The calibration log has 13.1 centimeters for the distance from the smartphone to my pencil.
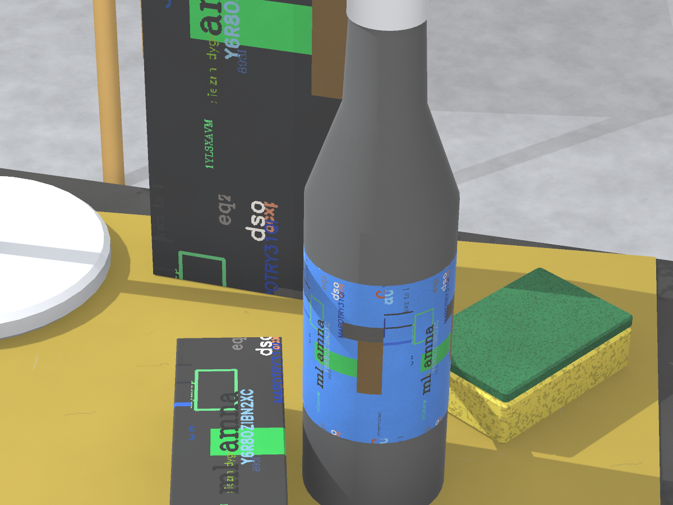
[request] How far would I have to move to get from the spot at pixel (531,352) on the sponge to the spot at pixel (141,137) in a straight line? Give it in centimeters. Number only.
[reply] 182.9
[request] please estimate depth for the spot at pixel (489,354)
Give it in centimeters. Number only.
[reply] 83.1
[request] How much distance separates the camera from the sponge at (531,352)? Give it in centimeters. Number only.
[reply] 83.3
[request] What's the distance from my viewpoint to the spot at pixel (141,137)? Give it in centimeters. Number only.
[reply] 261.6
